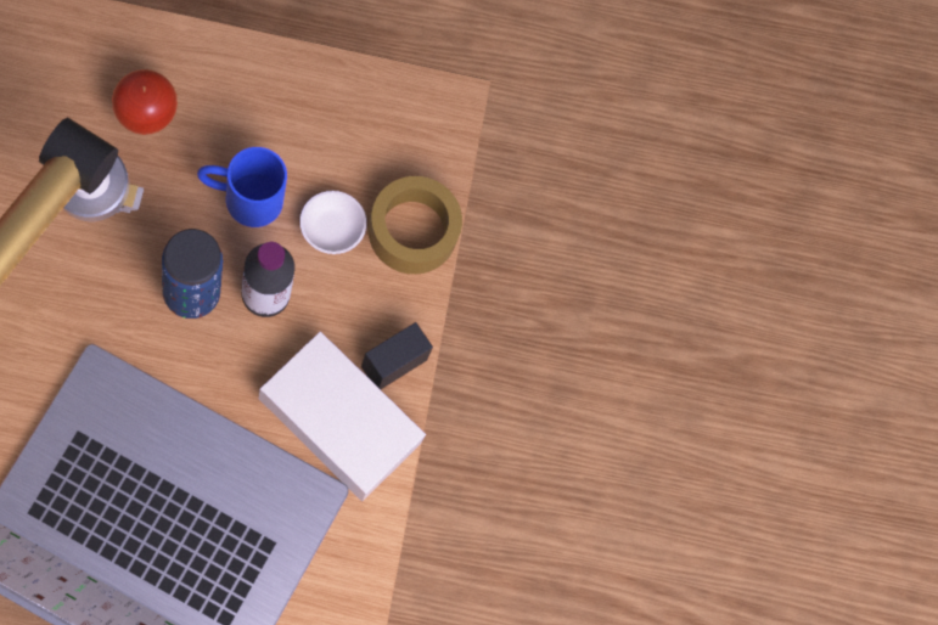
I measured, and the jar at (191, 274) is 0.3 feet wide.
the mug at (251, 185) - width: 0.4 feet.
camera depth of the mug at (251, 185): 11.3 feet.
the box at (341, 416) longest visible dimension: 0.8 feet.
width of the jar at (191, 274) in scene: 0.3 feet.
